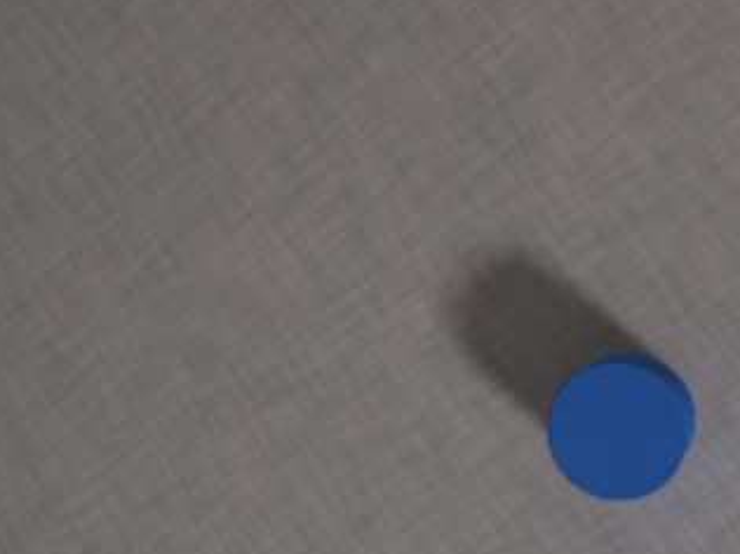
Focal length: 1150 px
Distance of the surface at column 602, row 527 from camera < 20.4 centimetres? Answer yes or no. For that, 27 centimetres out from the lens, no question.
no
